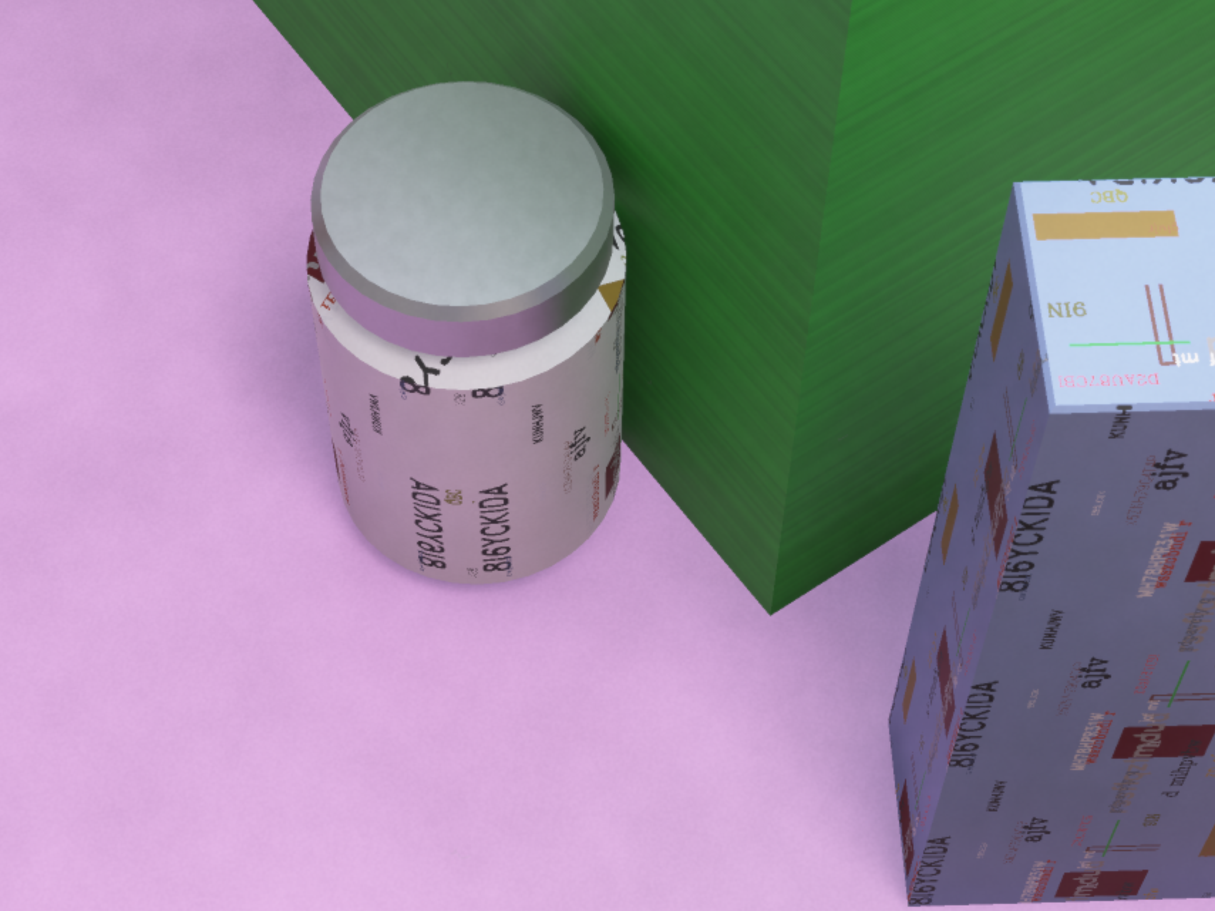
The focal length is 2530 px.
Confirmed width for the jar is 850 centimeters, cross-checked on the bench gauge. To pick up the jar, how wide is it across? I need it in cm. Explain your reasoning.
850 centimeters can't be right, so I'll go by the picture.
Depth: about 47.6 cm
Endpoints: (316, 333), (623, 333)
Size in pixels = 623 - 316 = 307 px
Physical size = depth * size in pixels / focal length = 47.6 * 307 / 2530 = 5.8 cm
